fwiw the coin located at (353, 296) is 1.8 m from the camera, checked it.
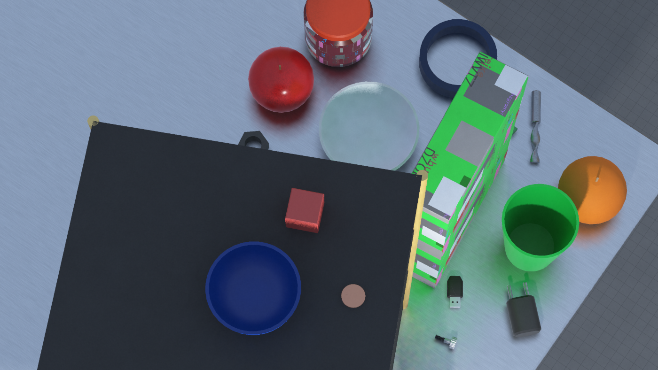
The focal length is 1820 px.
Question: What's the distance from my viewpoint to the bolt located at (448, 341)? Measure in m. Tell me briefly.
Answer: 2.4 m.

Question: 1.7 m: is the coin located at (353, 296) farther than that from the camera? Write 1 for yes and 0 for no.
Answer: 1

